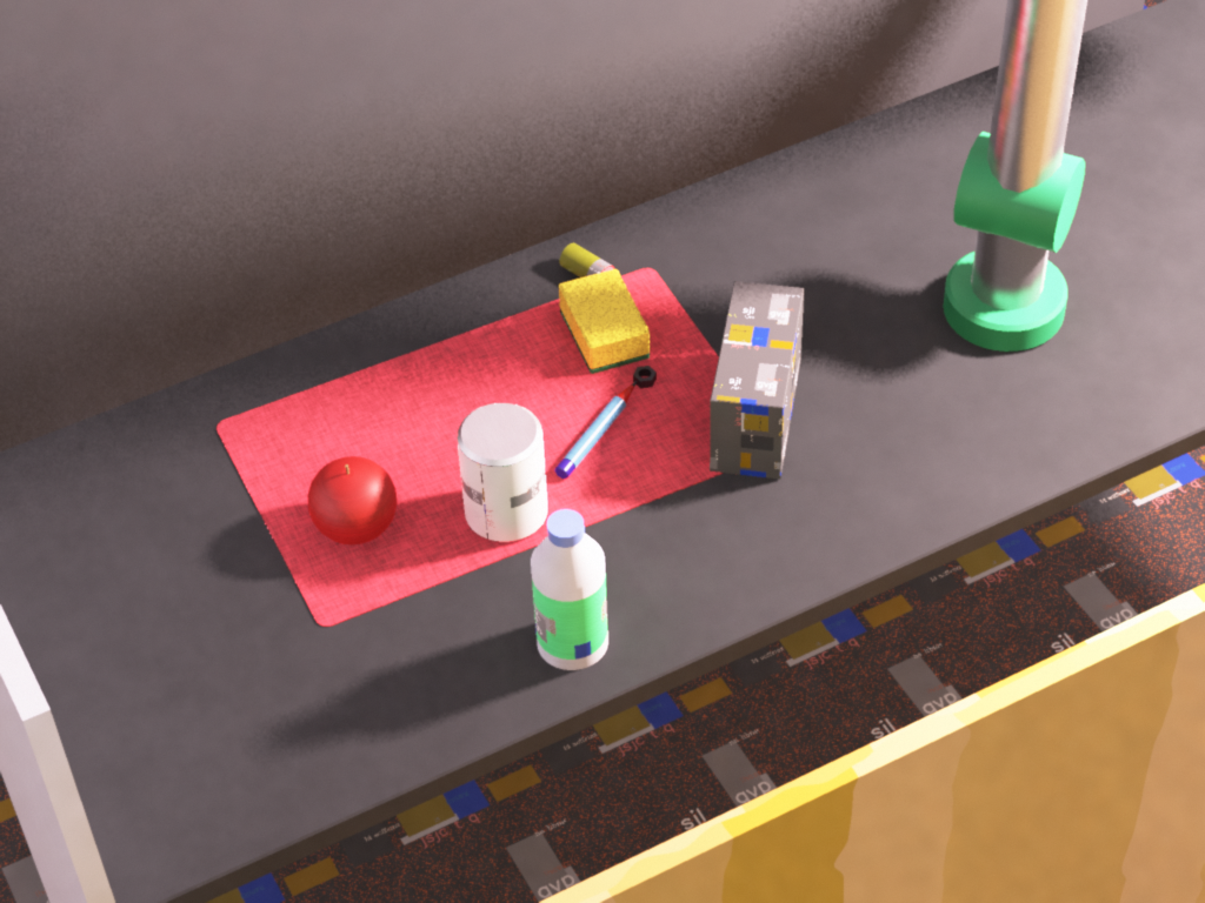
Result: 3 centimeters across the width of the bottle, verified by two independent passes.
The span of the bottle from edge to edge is 3 centimeters.
